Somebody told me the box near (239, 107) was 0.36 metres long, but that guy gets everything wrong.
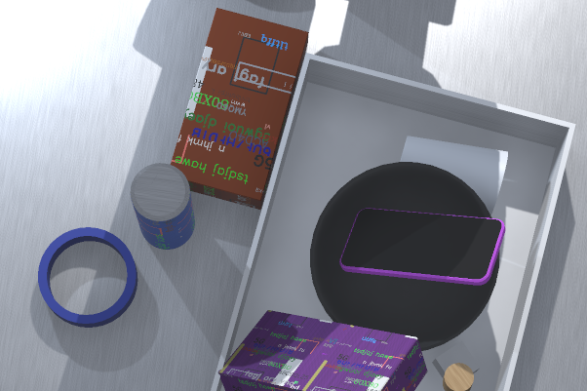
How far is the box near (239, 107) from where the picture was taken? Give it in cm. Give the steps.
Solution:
Physical size ~ 18.0 cm
Edge pixels: (213, 196), (263, 19)
Apparent size = sqrt((263 - 213)**2 + (196 - 19)**2) = 184 px
Focal length ~ 1660 px
Depth = focal length * physical size / apparent size = 1660 * 18.0 / 184 = 162.4 cm
